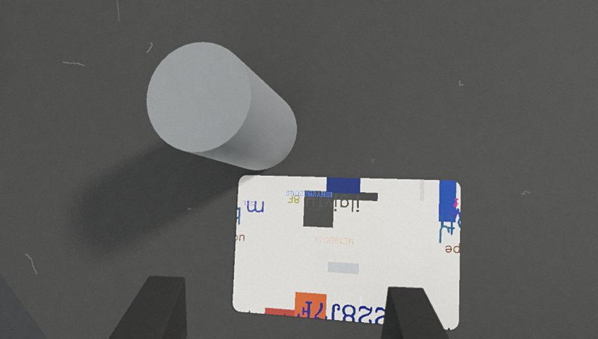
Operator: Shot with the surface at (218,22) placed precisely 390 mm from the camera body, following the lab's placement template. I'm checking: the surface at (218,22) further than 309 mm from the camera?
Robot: yes
